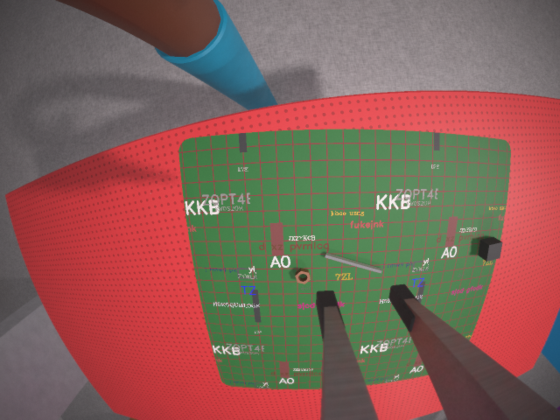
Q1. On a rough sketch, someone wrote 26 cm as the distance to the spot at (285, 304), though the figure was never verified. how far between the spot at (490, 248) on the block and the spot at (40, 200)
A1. 68.3 cm

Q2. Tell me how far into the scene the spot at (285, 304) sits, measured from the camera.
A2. 32 cm

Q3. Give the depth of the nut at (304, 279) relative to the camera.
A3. 30.4 cm

